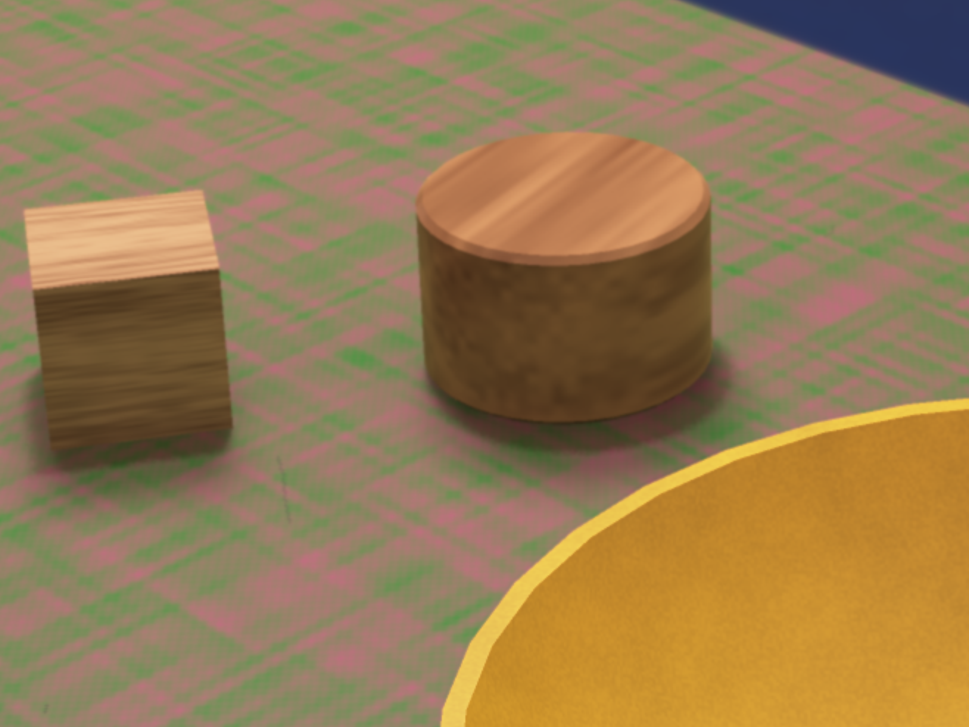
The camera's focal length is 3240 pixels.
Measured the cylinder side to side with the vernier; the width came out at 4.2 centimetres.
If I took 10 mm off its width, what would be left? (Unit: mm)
32 mm.
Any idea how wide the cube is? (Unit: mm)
26 mm.
